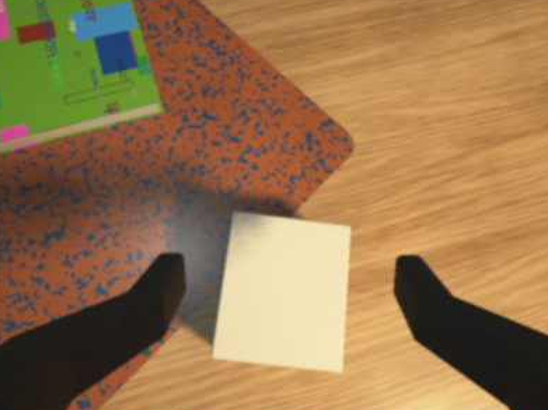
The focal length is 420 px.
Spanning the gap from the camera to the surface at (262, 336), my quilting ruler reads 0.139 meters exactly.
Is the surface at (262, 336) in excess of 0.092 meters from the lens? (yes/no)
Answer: Yes.
